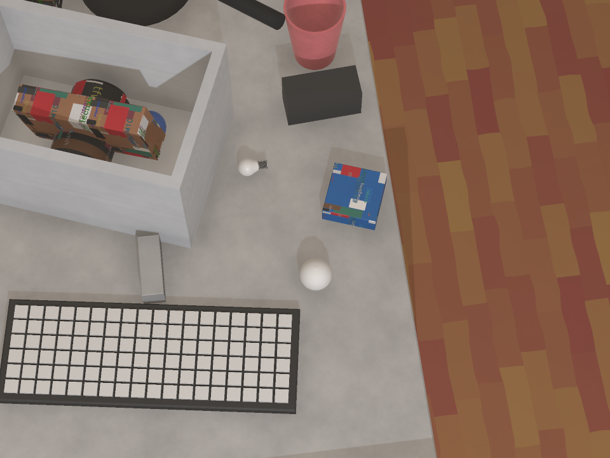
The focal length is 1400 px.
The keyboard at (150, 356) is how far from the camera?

1.68 metres.

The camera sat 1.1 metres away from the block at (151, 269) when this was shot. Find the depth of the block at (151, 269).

1.1 metres.

